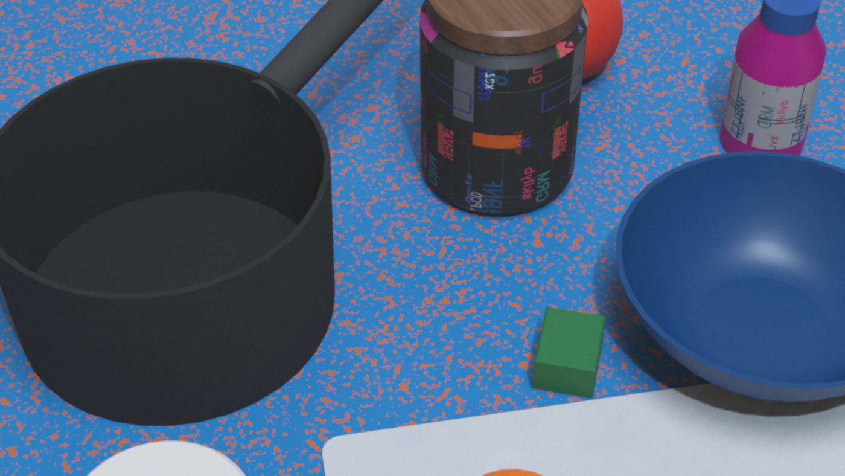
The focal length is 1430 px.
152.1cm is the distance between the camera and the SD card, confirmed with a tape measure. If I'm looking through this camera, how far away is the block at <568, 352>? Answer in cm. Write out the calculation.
Actual size ≈ 3.0 cm
Edges: (537, 346), (599, 357)
Apparent size = √((599 - 537)² + (357 - 346)²) = 63 px
Depth = focal length × actual size / apparent size = 1430 × 3.0 / 63 = 68.1 cm
